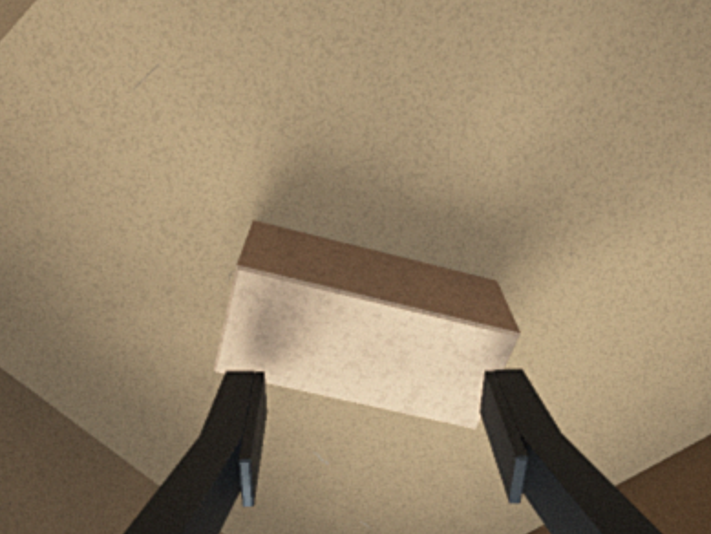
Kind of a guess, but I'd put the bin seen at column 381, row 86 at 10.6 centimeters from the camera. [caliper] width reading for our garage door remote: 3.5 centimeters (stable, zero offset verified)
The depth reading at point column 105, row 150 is 16 centimeters.
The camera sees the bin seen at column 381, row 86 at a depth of 15.3 centimeters.
